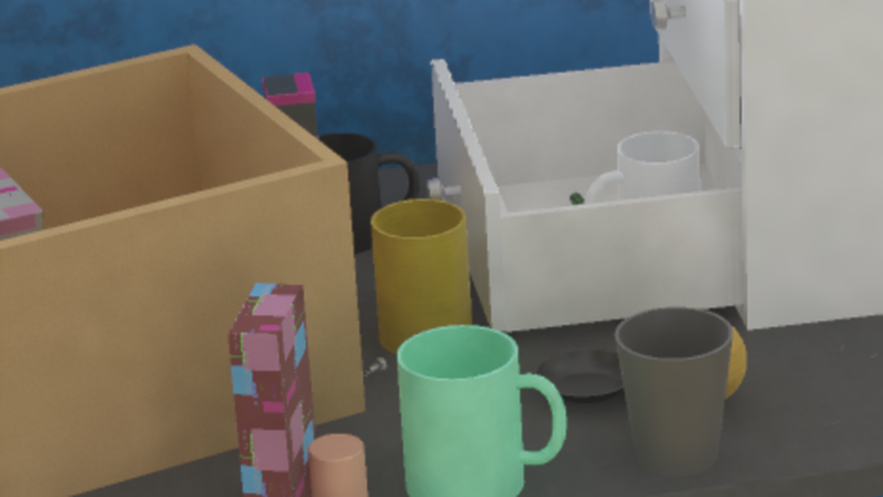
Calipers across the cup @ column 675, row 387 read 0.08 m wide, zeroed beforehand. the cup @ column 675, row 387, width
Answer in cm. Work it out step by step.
True span ≈ 8.0 cm (as stated)
Answer: 8.0 cm
